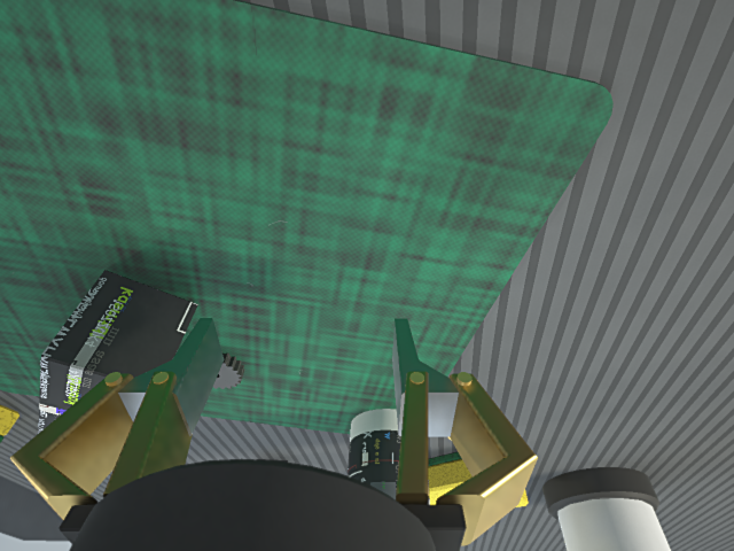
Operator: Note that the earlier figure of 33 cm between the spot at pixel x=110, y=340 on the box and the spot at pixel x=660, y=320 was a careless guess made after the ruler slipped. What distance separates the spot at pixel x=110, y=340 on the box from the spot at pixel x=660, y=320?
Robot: 26 cm
